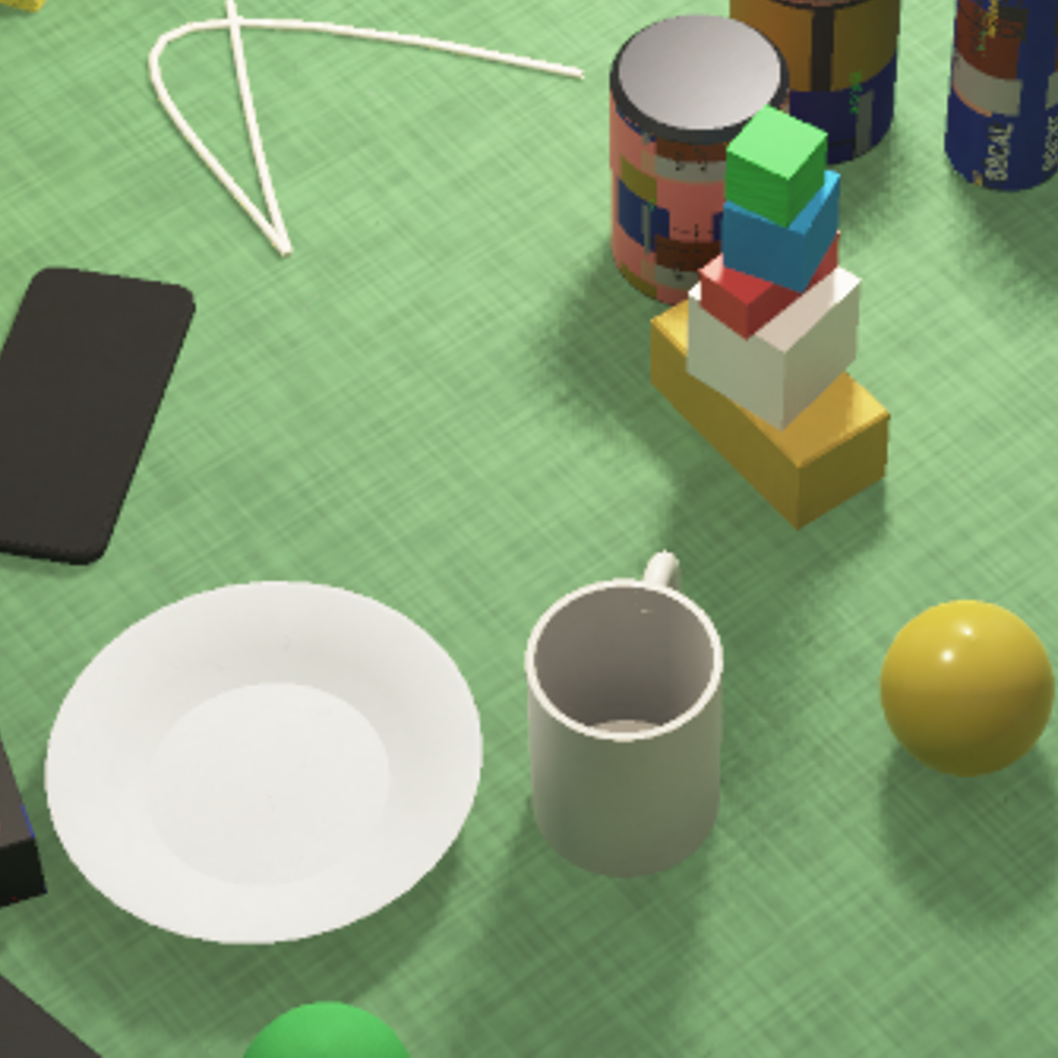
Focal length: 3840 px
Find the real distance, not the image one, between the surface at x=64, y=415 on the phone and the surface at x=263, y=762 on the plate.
0.19 m
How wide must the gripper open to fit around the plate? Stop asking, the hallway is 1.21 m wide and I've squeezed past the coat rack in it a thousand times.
0.16 m
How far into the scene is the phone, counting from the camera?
1.58 m
